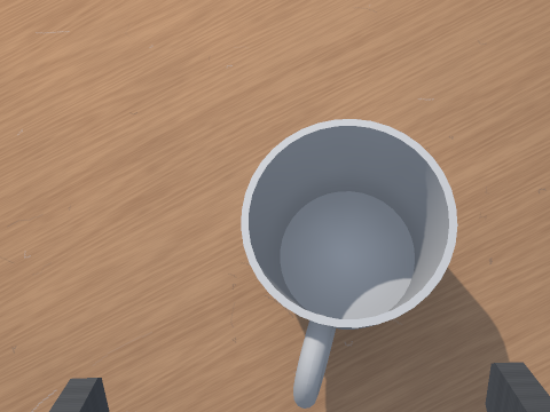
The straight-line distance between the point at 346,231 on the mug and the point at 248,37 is 15.1cm.
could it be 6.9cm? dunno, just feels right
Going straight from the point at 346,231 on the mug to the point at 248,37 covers 15.1cm.
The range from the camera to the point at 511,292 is 26.6cm.
